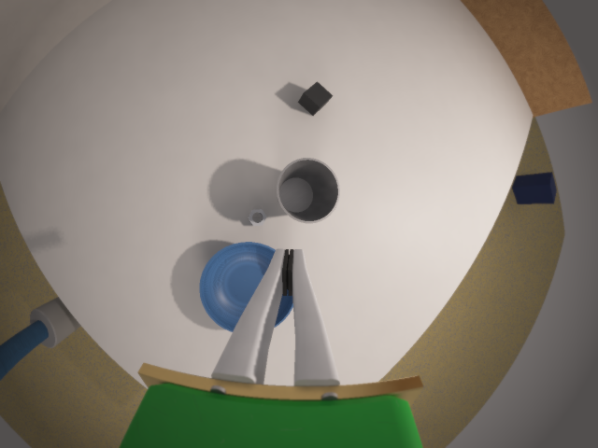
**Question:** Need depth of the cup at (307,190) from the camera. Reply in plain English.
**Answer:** It's 40.1cm away.

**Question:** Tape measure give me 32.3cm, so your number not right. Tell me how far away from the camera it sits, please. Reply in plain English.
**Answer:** The depth is 32.3cm.

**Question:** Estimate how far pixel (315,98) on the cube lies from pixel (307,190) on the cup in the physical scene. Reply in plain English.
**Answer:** 12.9cm

